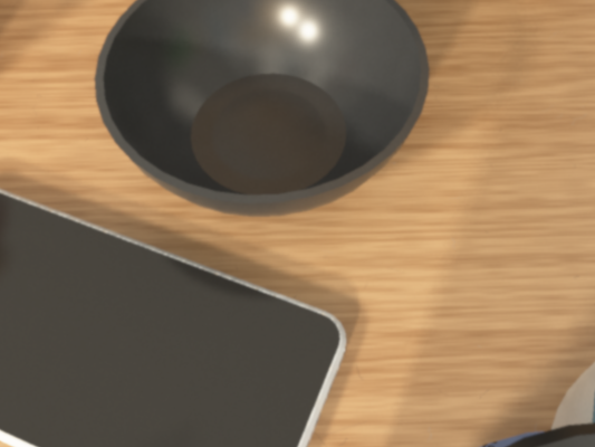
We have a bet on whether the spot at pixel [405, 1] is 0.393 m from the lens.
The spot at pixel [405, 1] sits 0.318 m from the camera.
